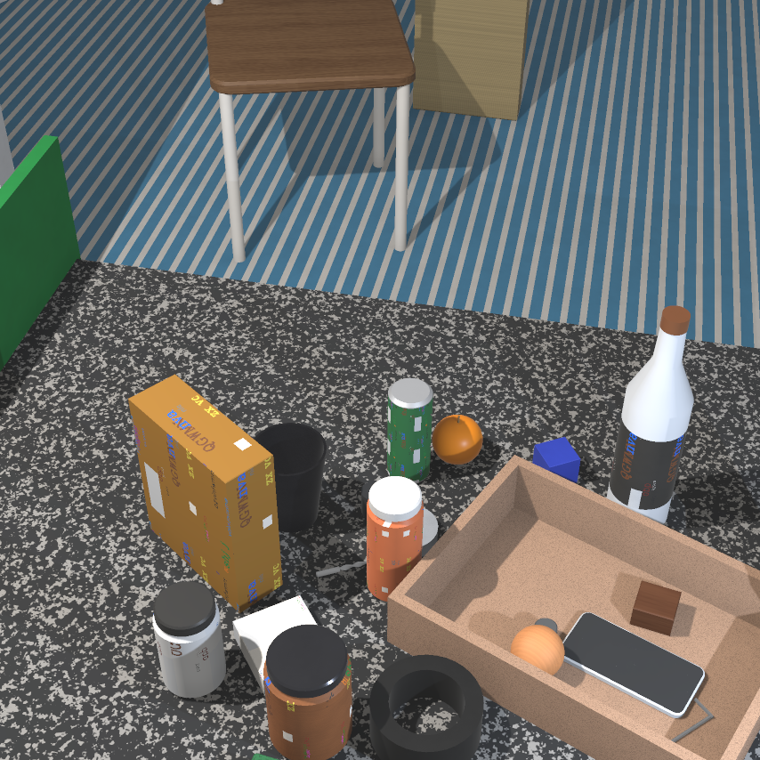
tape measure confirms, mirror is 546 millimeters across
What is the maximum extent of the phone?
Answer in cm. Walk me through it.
Depth ≈ 131.6 cm
Edges: (569, 633), (694, 696)
Apparent size = √((694 − 569)² + (696 − 633)²) = 140 px
Focal length ≈ 1230 px
Real size = depth × apparent size ÷ focal length = 131.6 × 140 ÷ 1230 = 15.0 cm
